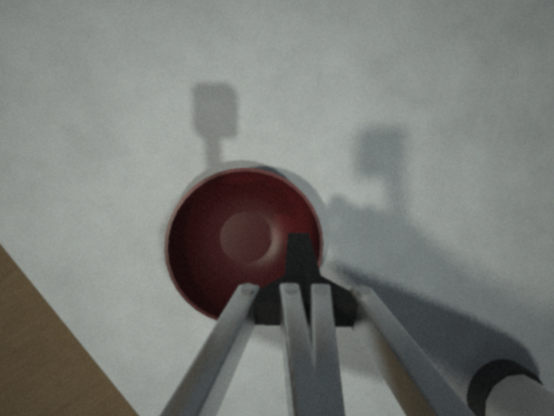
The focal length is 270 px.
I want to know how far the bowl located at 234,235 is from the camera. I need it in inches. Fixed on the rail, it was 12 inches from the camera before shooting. That's 12 inches.
